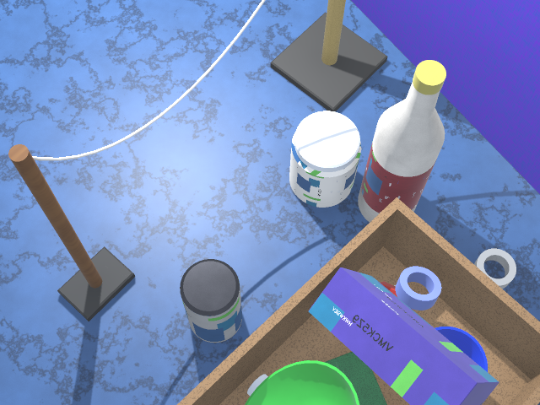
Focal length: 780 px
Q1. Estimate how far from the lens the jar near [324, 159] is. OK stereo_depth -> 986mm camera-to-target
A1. 986mm

